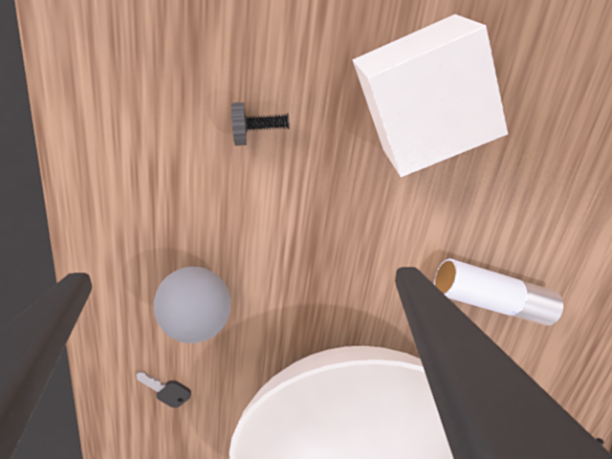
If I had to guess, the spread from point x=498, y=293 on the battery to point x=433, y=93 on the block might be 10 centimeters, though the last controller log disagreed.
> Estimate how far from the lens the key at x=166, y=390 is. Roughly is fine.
31 centimeters
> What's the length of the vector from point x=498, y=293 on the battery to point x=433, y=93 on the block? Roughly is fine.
13 centimeters
